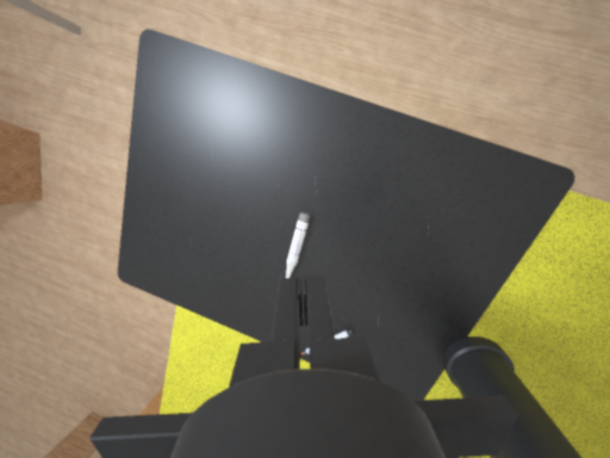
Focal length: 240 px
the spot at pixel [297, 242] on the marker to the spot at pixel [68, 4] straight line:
169 cm
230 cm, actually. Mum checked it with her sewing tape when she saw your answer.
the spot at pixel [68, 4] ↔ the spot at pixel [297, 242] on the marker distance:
230 cm
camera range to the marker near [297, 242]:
49 cm
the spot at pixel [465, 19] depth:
117 cm
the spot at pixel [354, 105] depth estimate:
42 cm
